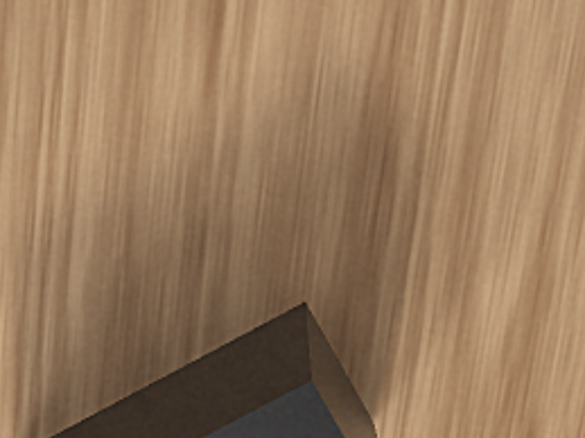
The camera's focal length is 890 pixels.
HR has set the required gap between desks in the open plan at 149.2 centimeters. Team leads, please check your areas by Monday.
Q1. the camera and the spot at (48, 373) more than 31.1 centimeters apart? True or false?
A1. False.

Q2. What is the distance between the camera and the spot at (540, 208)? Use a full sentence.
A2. The z-distance from the camera to the spot at (540, 208) is 24.5 centimeters.

